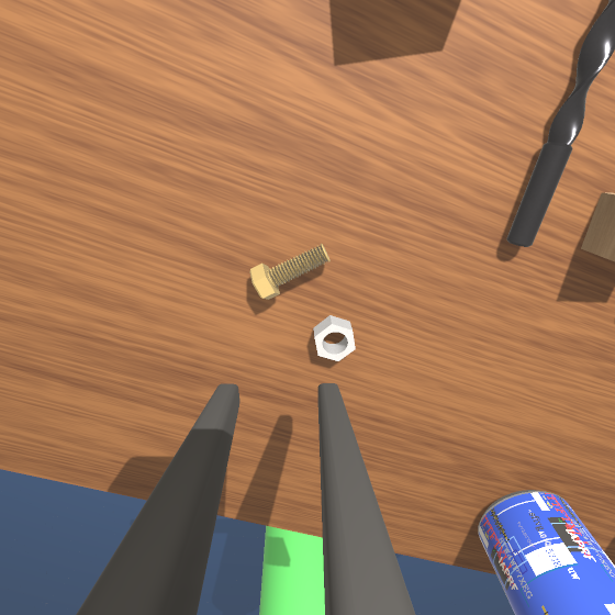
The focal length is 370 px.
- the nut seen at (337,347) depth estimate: 6.3 inches
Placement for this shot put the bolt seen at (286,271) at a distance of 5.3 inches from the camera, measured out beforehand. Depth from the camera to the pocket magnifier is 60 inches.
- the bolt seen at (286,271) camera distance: 5.3 inches
